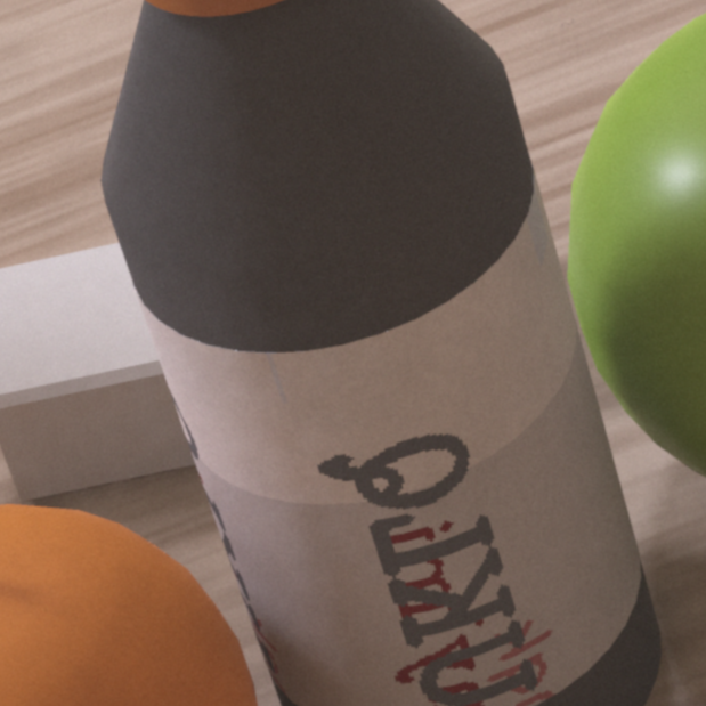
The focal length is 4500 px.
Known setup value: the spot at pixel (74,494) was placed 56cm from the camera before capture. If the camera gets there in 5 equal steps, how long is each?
11.2cm
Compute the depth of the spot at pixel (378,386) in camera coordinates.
46.2cm
